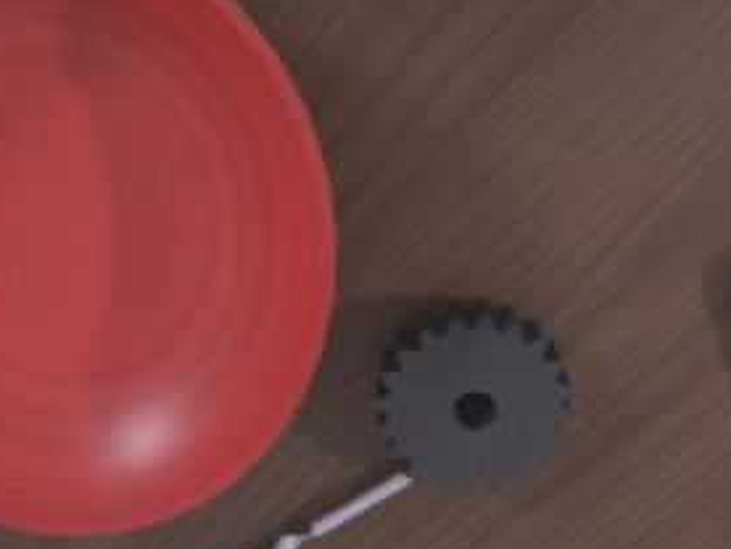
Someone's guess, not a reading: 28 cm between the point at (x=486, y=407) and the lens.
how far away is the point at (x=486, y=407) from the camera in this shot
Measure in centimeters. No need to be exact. 20
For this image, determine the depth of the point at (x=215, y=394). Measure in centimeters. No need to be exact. 19
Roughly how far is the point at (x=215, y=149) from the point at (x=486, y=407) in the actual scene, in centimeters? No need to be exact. 9
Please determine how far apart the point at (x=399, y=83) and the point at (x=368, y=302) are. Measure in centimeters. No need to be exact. 5
